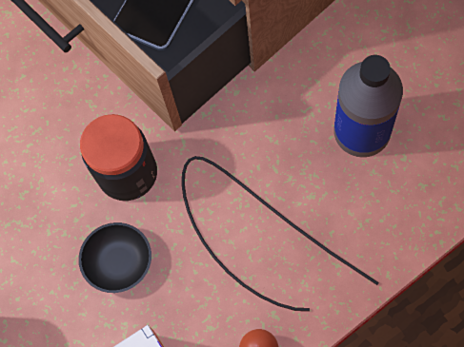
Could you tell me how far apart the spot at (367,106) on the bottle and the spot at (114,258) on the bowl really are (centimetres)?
33 cm.
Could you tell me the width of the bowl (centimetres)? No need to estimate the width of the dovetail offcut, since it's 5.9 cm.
7.9 cm.
